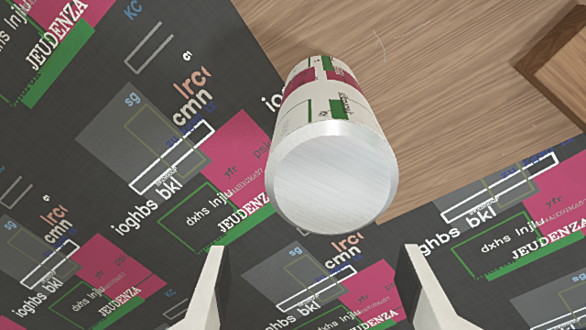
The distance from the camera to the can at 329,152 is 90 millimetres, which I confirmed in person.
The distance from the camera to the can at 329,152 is 90 millimetres.
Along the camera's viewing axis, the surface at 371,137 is 89 millimetres out.
